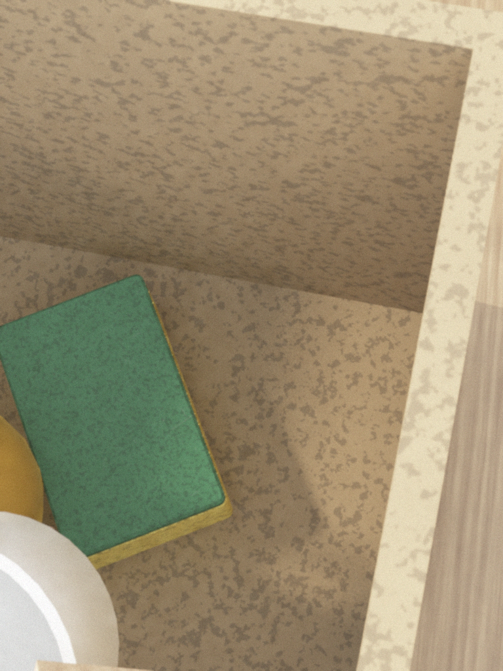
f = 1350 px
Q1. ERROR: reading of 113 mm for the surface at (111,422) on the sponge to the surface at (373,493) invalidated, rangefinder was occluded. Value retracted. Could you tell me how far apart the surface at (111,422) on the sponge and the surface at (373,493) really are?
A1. about 102 mm

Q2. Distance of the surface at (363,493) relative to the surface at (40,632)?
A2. about 141 mm

